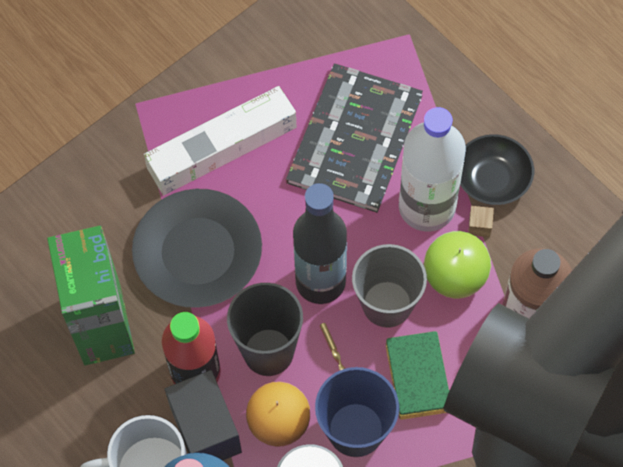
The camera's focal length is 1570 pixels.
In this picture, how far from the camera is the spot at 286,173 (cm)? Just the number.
192
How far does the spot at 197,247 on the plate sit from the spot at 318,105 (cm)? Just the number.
24
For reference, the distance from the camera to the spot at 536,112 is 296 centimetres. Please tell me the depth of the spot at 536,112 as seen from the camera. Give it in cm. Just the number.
296
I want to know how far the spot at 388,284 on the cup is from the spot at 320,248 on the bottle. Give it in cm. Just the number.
17
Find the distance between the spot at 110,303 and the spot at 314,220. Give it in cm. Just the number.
23
